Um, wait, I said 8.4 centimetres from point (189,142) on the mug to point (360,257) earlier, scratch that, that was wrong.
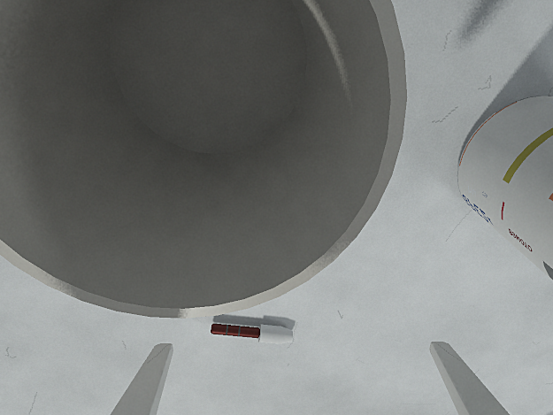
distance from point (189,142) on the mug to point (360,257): 11.6 centimetres.
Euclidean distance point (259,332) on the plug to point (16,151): 17.7 centimetres.
